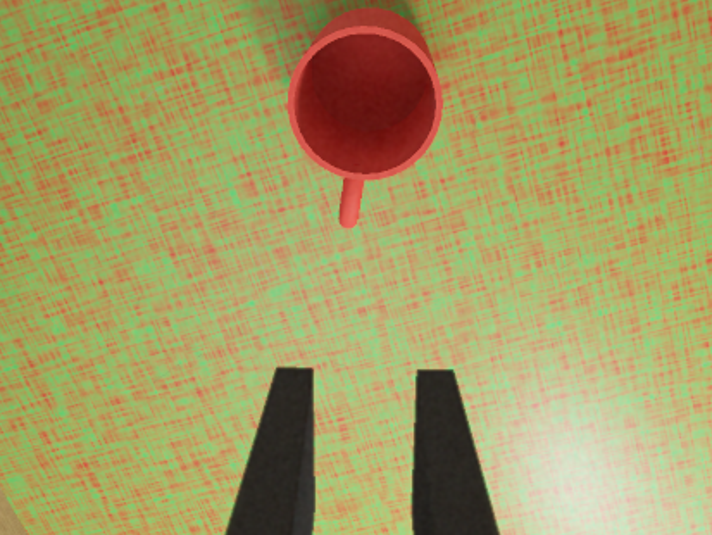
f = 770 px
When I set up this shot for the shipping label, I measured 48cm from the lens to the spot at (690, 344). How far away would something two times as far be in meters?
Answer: 0.96 meters
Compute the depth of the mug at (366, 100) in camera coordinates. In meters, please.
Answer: approx. 0.423 meters
